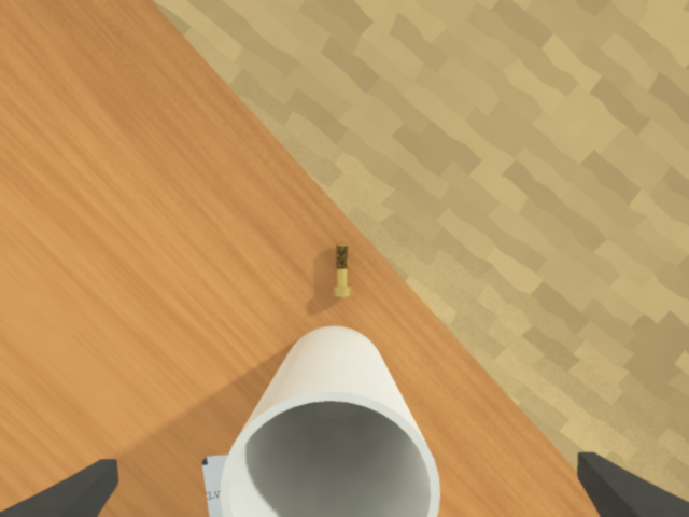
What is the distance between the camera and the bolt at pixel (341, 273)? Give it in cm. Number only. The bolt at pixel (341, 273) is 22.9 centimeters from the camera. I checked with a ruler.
22.9

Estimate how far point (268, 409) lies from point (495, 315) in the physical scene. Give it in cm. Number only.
11.4

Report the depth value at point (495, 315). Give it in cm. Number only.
23.8

